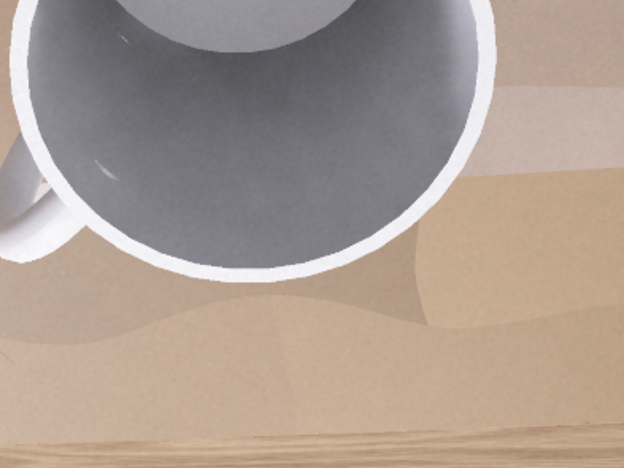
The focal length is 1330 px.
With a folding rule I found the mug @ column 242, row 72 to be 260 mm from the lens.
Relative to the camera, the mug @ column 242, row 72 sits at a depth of 260 mm.
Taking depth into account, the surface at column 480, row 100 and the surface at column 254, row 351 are 137 mm apart.
